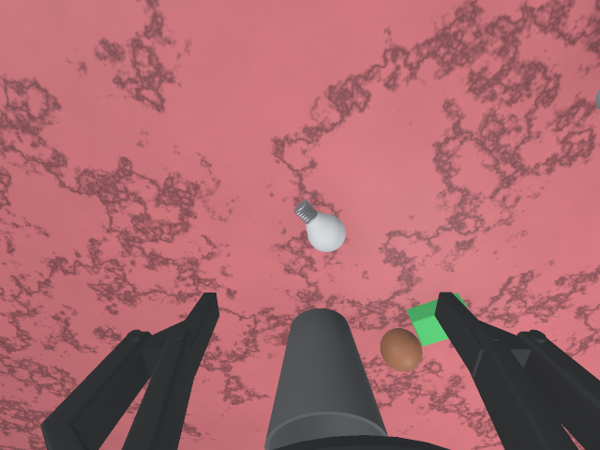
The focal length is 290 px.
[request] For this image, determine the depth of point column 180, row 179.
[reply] 23 centimetres.
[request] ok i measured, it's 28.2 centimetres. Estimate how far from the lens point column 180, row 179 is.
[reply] 28.2 centimetres, as you mentioned.
